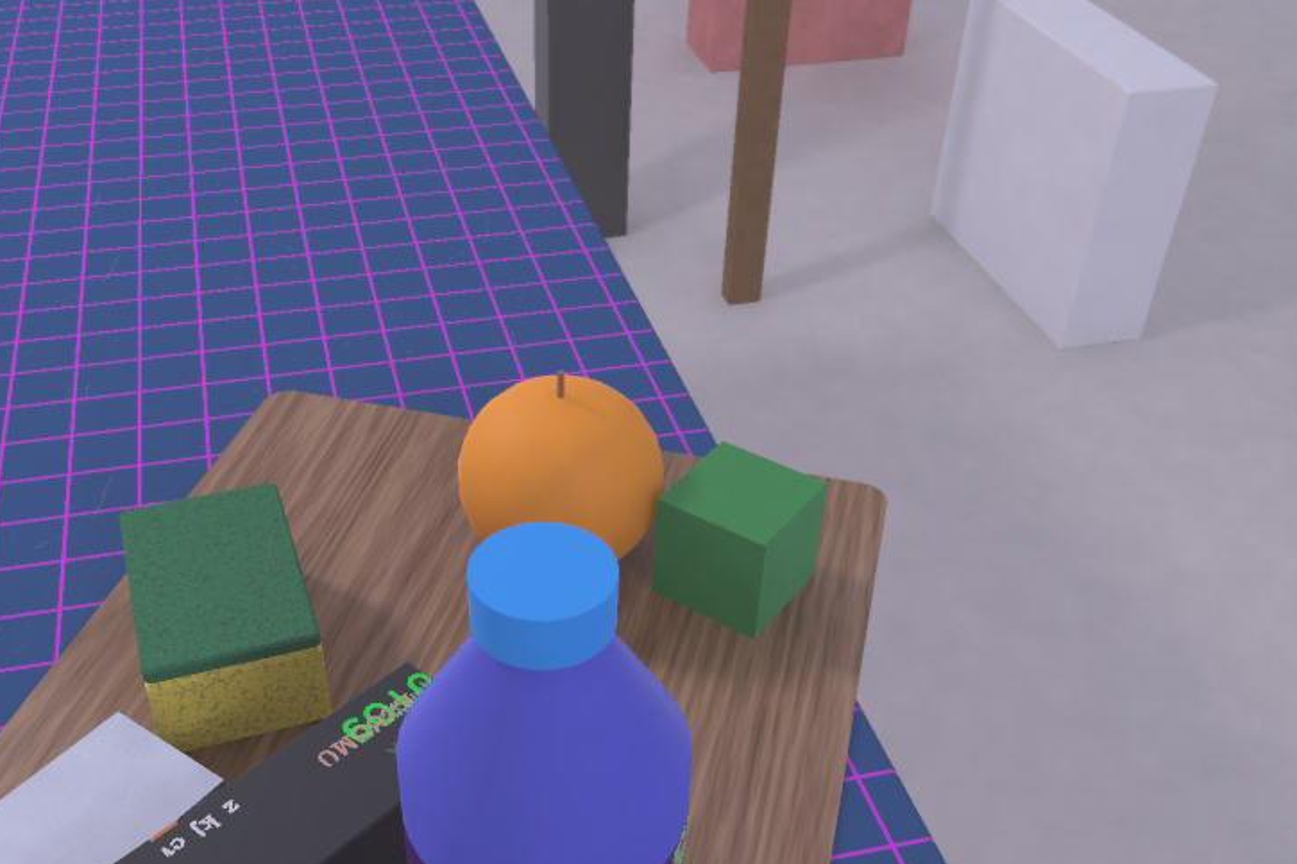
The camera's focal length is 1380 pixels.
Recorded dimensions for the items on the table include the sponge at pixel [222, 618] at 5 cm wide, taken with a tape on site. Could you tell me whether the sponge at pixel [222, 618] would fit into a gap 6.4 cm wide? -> yes
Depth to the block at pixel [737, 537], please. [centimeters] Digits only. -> 43.2
